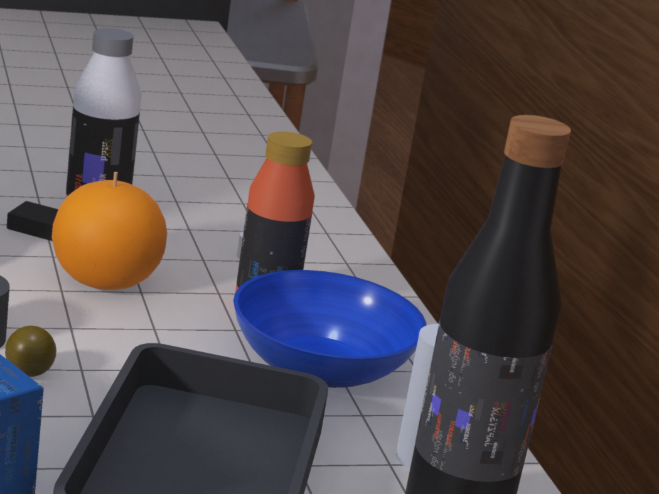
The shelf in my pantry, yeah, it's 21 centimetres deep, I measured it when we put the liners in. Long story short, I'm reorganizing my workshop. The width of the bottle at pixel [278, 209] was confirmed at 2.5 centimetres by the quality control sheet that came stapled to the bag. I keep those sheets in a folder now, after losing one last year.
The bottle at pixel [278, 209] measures 2.5 centimetres across.
